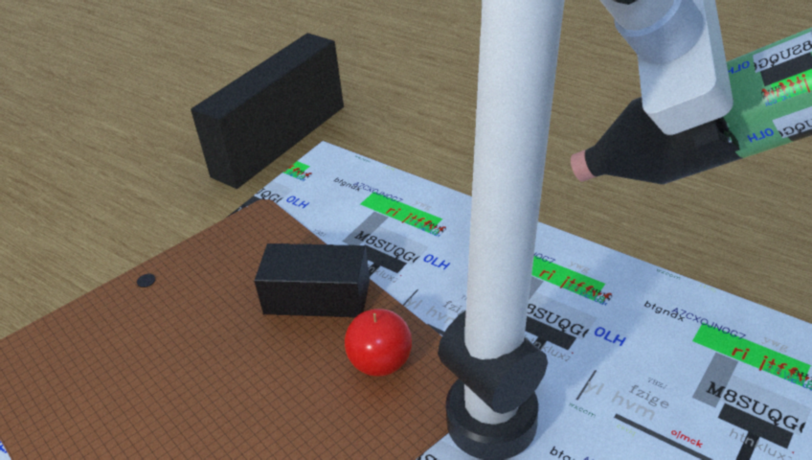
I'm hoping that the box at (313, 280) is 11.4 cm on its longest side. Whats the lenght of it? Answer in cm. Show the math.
Distance from the camera ≈ 86.1 cm
Opposite edges: (255, 279), (369, 281)
Apparent span = sqrt((369 - 255)^2 + (281 - 279)^2) = 114 px
Focal length ≈ 800 px
True span = distance from the camera * apparent span / focal length = 86.1 * 114 / 800 = 12.3 cm
